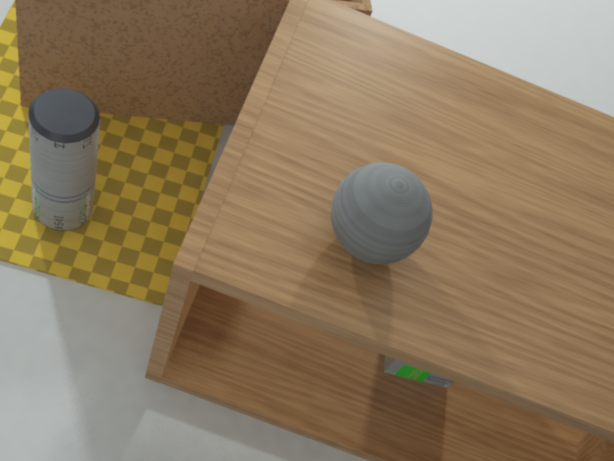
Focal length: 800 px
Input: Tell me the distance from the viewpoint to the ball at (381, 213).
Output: about 0.494 m
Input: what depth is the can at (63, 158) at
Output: about 0.618 m
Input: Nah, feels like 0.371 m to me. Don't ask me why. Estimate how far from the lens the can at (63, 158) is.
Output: about 0.618 m
